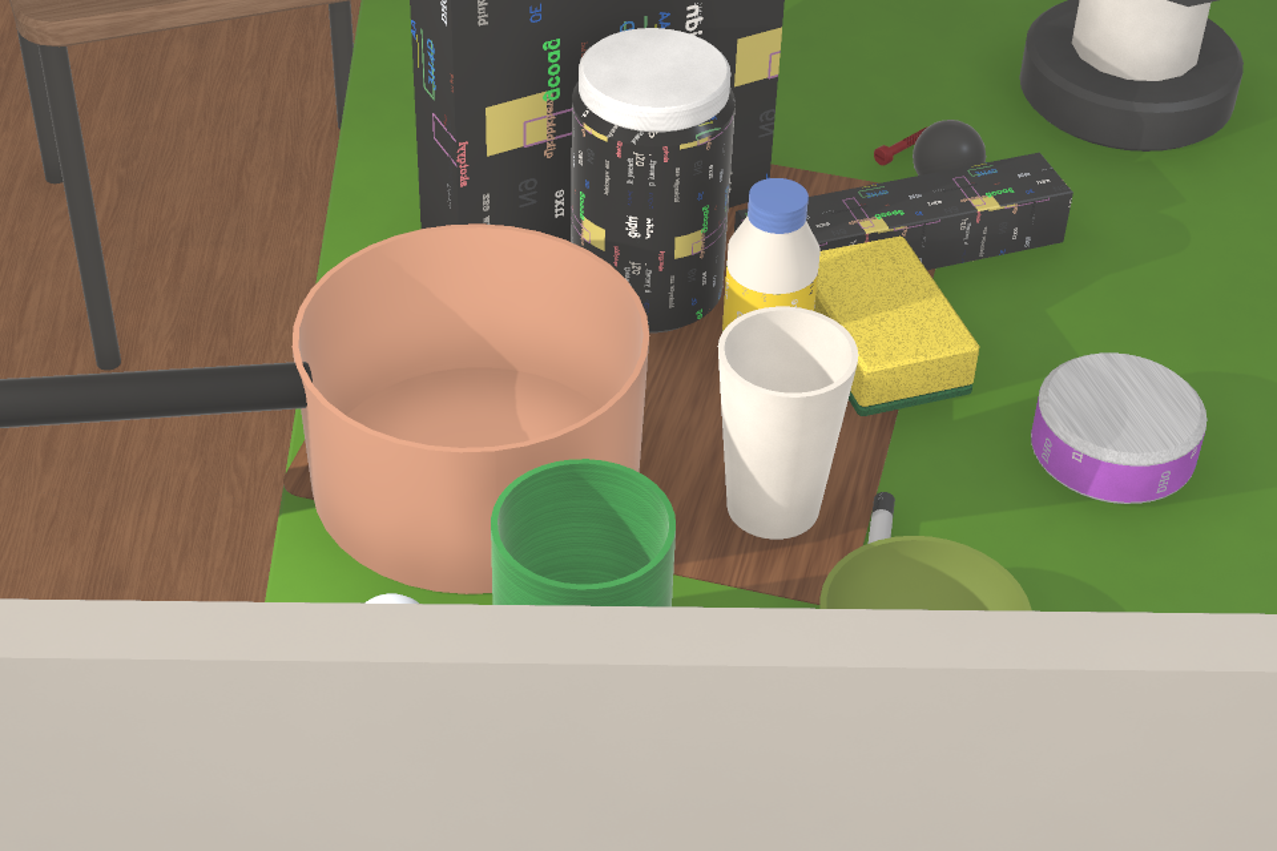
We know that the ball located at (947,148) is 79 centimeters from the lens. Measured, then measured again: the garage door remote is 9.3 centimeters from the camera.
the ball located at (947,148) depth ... 79 centimeters
